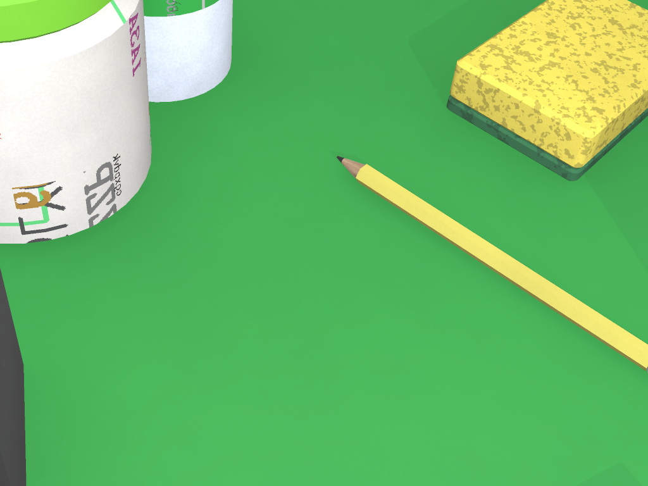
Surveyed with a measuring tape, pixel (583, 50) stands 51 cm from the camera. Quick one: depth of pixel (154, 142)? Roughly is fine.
48 cm
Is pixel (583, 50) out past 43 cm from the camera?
yes
